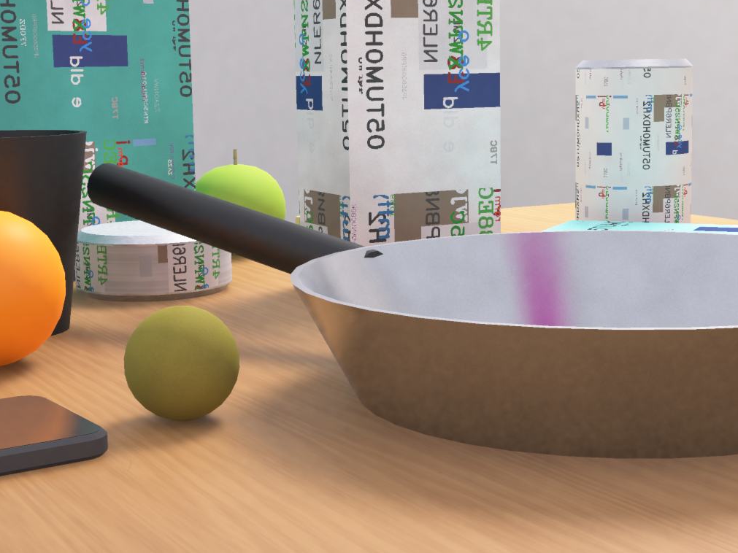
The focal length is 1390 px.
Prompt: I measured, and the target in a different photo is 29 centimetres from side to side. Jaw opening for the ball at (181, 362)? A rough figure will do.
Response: 4 centimetres

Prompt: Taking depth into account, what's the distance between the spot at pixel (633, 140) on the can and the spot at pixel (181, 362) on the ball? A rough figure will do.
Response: 38 centimetres

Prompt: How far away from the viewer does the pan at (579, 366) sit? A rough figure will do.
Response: 41 centimetres

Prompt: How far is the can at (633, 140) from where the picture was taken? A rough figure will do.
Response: 77 centimetres

